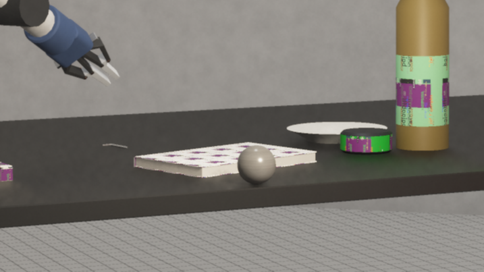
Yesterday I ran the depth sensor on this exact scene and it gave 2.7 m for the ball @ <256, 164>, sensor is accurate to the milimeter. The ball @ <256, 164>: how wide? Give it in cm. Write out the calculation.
Distance ≈ 270.0 cm (given)
Opposite edges: (237, 164), (275, 164)
Size in the image = 275 − 237 = 38 px
Focal length ≈ 1860 px
Physical size = distance × size in the image / focal length = 270.0 × 38 / 1860 = 5.5 cm
